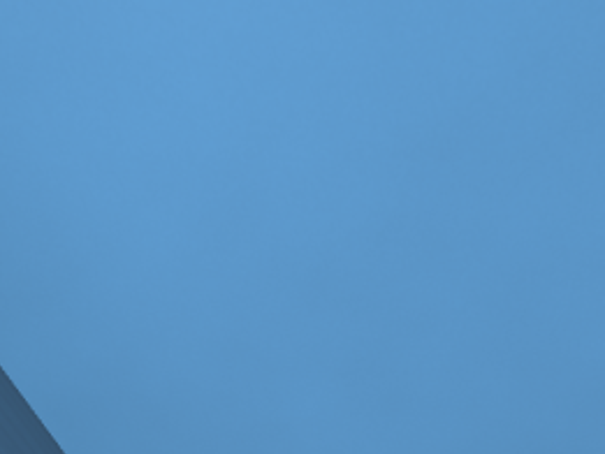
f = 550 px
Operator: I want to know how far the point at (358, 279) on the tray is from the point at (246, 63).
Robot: 3.9 cm.
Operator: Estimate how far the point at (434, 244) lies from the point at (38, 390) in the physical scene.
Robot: 8.5 cm.
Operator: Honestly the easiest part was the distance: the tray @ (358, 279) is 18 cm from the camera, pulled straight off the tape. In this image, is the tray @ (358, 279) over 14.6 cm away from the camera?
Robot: Yes.
